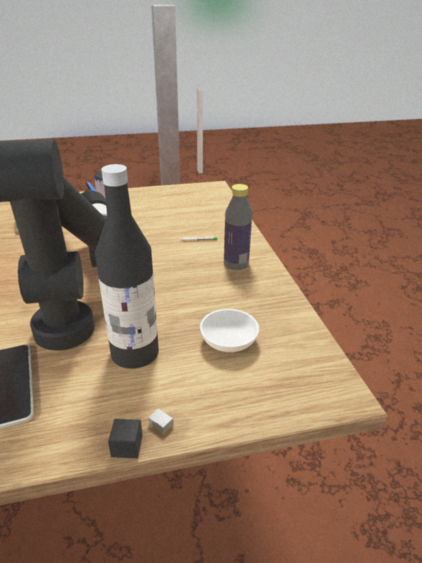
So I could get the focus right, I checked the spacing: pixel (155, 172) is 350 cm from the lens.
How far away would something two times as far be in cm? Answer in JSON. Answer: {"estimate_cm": 700}
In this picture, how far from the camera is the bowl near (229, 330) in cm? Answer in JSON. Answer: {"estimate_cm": 65.1}
